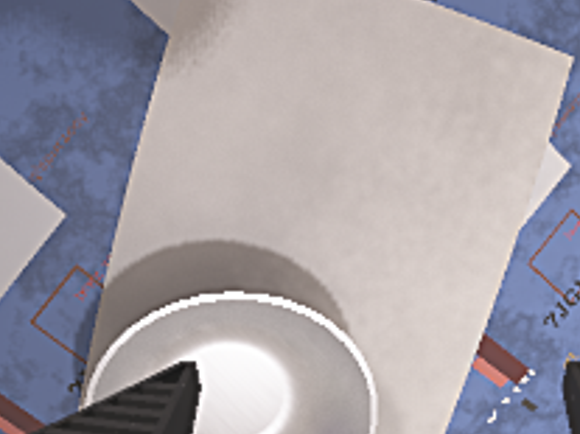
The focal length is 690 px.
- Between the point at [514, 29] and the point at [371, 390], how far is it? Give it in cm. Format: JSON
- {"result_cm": 20.2}
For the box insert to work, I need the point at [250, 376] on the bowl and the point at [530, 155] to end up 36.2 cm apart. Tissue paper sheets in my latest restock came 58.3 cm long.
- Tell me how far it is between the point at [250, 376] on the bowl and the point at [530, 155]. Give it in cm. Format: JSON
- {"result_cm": 19.3}
